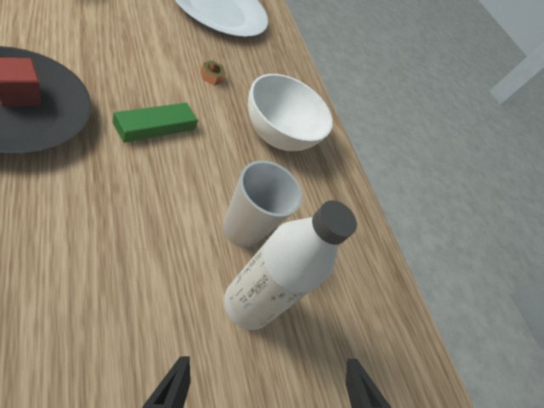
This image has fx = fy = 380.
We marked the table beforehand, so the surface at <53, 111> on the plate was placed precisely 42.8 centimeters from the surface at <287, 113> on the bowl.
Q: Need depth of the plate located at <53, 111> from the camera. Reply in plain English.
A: The camera is 57.7 centimeters from the plate located at <53, 111>.
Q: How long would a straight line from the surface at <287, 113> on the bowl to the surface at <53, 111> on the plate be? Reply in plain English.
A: It's 42.8 centimeters.
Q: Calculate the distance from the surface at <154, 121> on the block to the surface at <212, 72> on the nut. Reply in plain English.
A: It comes to 20.1 centimeters.
